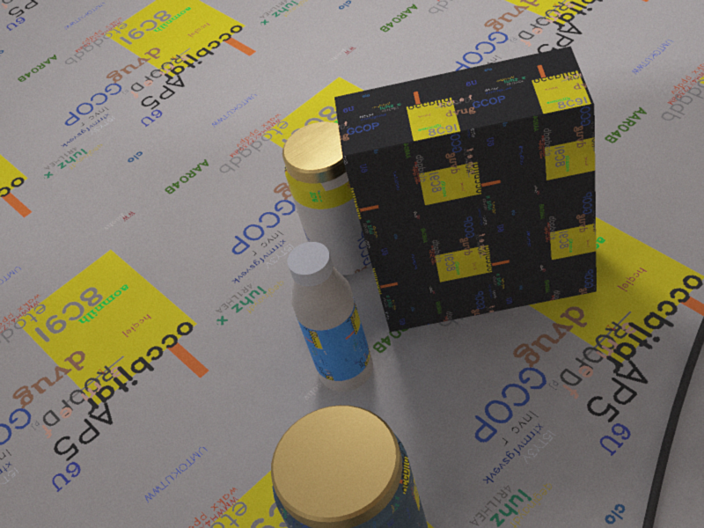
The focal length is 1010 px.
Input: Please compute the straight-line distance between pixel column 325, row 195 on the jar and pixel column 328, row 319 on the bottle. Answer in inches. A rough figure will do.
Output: roughly 4in
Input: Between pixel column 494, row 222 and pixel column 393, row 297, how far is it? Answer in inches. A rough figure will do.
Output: roughly 4in
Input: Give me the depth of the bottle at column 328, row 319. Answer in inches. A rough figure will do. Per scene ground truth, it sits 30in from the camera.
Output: 30in
